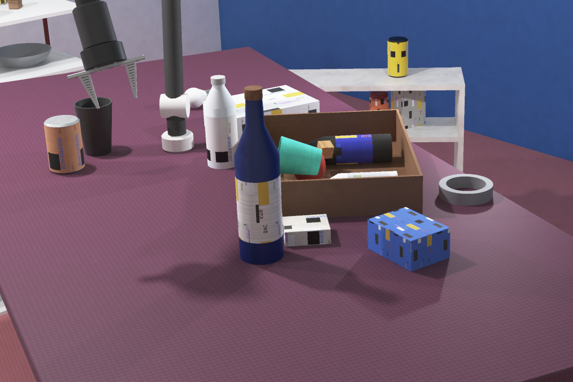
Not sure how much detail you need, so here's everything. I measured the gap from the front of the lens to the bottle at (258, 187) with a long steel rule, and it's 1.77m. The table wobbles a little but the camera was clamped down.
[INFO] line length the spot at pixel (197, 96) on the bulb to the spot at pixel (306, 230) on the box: 0.84m.
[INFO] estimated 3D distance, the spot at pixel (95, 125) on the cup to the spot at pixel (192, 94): 0.36m.
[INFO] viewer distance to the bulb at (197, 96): 2.62m.
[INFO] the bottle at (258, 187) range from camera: 1.77m.
